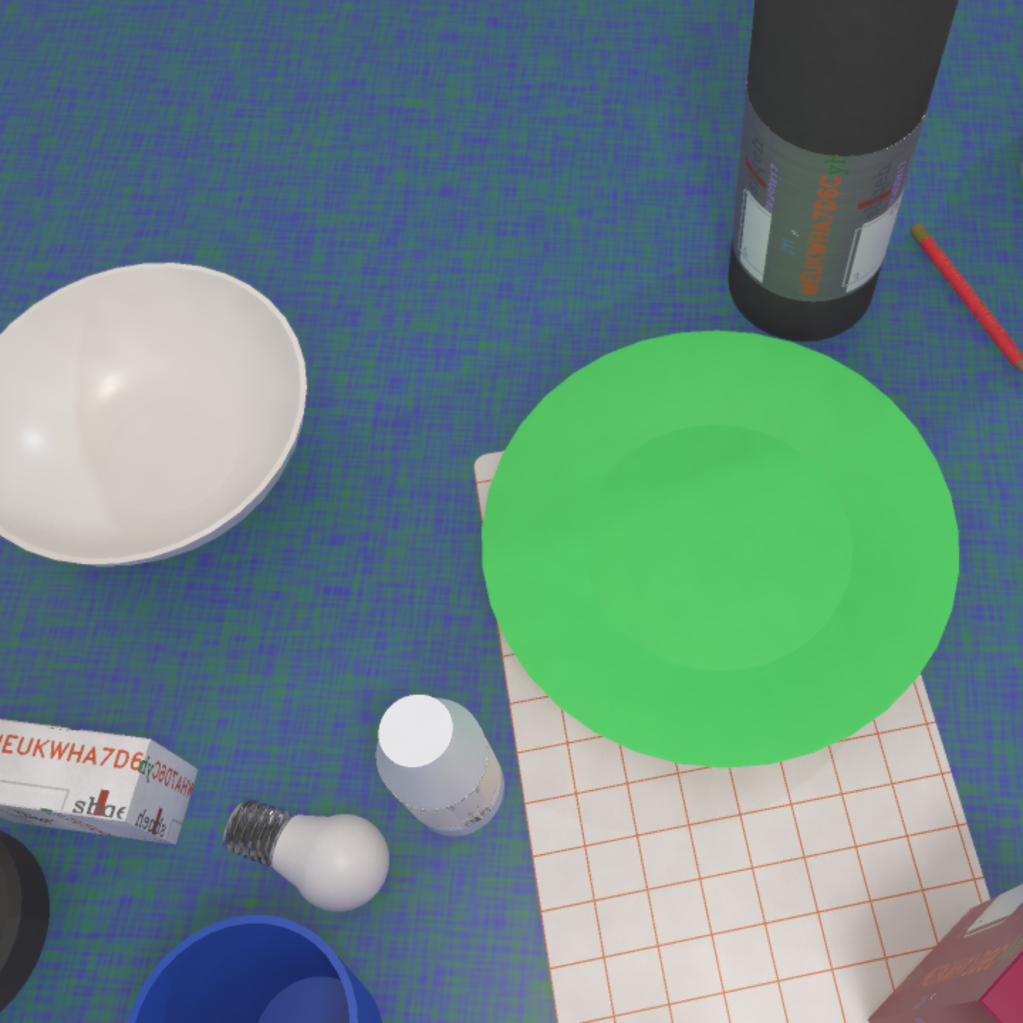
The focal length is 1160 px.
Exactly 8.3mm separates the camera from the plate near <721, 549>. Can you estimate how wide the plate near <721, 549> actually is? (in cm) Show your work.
8.3mm can't be right, so I'll go by the picture.
Distance from the camera ≈ 60.4 cm
Endpoints: (482, 549), (958, 549)
Apparent size = 958 − 482 = 476 px
Real size = distance from the camera × apparent size ÷ focal length = 60.4 × 476 ÷ 1160 = 24.8 cm
